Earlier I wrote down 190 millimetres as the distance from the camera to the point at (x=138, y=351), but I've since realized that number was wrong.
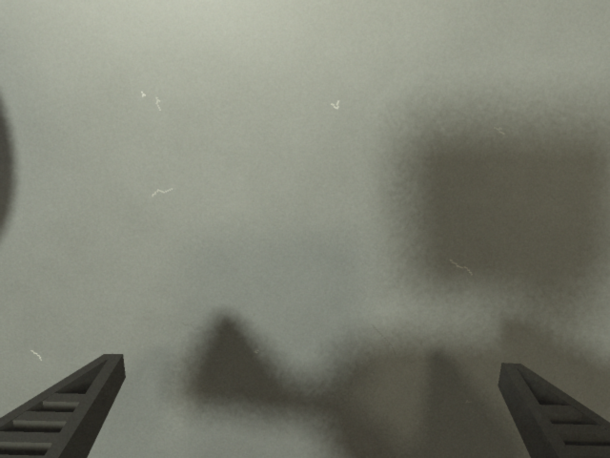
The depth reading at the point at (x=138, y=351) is 169 millimetres.
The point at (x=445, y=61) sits 136 millimetres from the camera.
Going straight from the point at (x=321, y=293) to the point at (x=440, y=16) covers 79 millimetres.
